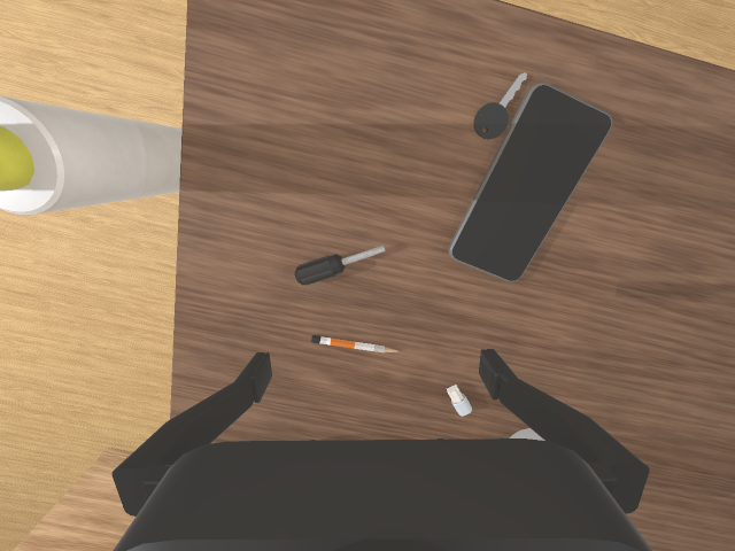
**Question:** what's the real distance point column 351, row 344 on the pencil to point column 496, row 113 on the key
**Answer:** Approx. 23.8 centimetres.

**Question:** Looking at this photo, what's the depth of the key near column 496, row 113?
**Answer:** Approx. 25 centimetres.

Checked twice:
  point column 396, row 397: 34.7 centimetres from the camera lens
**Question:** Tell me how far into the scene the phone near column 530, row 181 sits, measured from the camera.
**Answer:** Approx. 26.3 centimetres.

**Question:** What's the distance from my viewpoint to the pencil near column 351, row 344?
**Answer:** Approx. 31.7 centimetres.

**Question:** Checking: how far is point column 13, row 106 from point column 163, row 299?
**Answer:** Approx. 106 centimetres.

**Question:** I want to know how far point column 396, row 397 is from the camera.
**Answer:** 34.7 centimetres.

